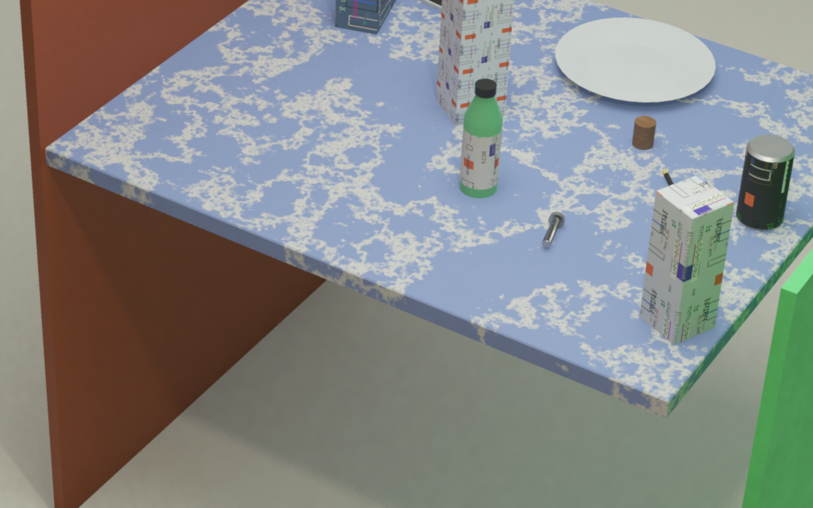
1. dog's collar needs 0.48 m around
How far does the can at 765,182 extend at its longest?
Along its longest axis, the can at 765,182 measures 0.13 m.
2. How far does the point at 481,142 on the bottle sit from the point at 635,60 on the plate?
As the crow flies, the point at 635,60 on the plate to the point at 481,142 on the bottle is 0.46 m.
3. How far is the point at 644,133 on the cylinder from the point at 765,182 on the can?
Measured in 3D, the distance from the point at 644,133 on the cylinder to the point at 765,182 on the can is 0.25 m.
